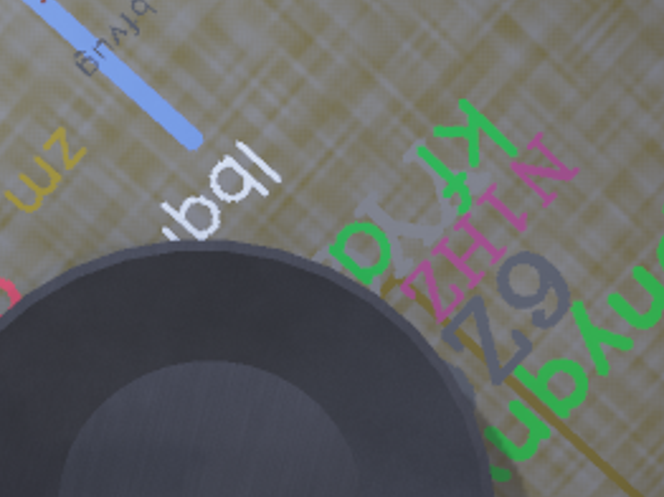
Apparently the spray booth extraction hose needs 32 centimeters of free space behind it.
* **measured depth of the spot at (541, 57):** 25.7 centimeters
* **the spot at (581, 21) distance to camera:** 25.8 centimeters
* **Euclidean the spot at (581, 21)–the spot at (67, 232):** 16.3 centimeters
